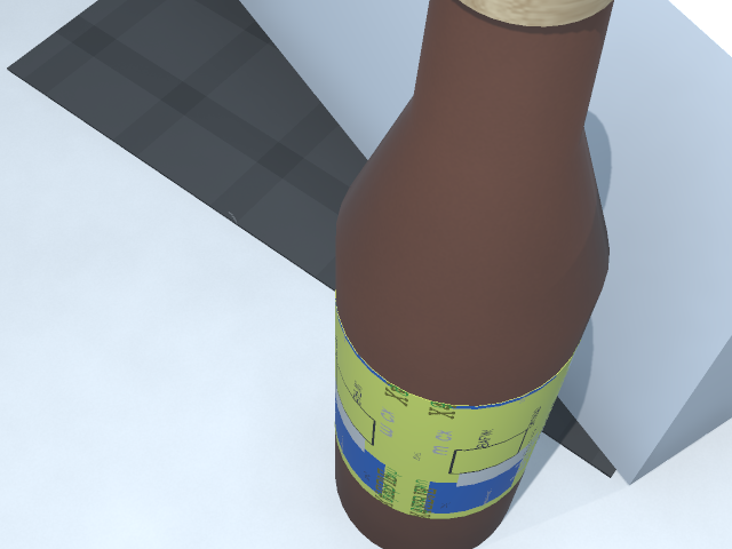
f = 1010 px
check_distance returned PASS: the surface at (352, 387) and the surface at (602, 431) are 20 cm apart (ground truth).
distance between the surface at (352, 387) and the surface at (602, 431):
20 cm.
